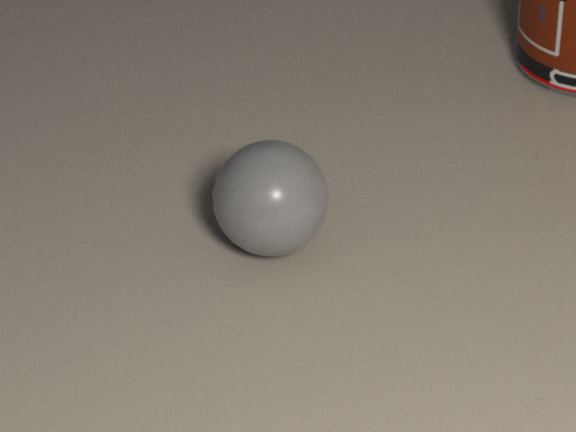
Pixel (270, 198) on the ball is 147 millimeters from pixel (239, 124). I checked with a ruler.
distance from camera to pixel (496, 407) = 713 millimeters
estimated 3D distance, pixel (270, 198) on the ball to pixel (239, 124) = 147 millimeters
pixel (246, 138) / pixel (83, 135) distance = 94 millimeters
